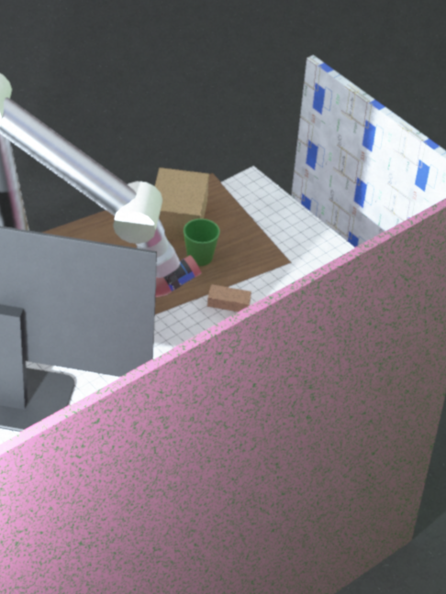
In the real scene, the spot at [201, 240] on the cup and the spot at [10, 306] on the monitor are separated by 66 centimetres, point to point.
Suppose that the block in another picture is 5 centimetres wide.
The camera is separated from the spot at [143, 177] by 490 centimetres.
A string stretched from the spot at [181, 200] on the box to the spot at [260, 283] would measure 27 centimetres.
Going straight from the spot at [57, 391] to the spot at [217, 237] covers 53 centimetres.
